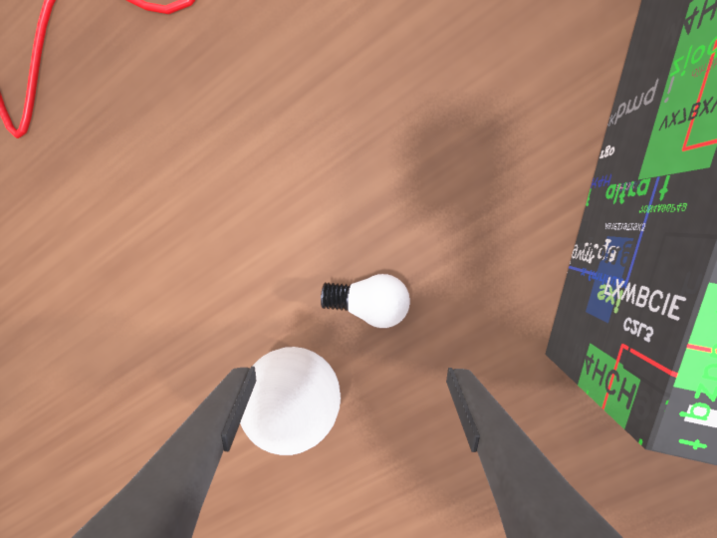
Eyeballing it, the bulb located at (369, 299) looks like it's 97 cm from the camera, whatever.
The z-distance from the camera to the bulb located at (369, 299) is 14 cm.
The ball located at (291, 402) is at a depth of 13 cm.
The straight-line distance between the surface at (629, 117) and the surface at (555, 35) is 4 cm.
